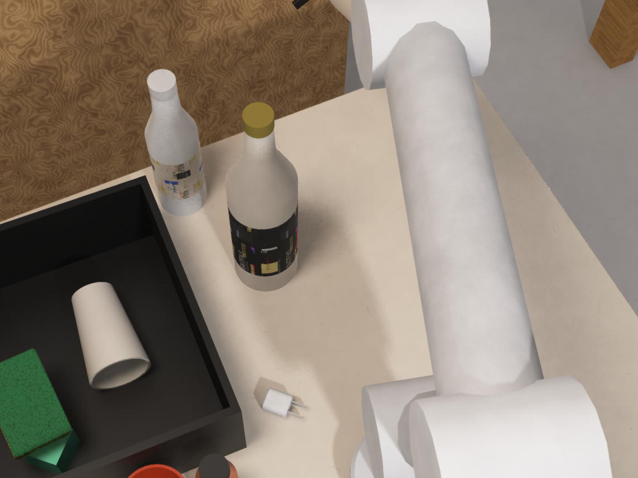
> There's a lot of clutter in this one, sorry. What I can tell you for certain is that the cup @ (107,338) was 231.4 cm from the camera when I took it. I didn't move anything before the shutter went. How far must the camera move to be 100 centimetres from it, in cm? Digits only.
131.4
